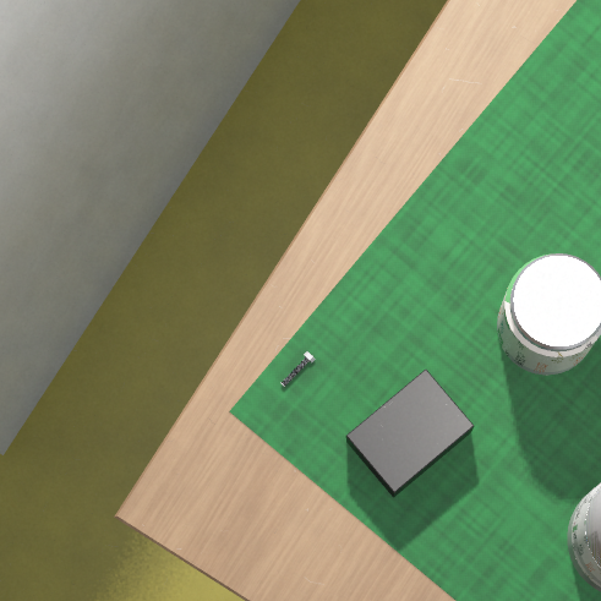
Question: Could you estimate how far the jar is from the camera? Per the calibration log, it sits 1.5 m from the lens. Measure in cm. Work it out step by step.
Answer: Distance from the camera = 150.0 cm, as given
Answer: 150.0 cm
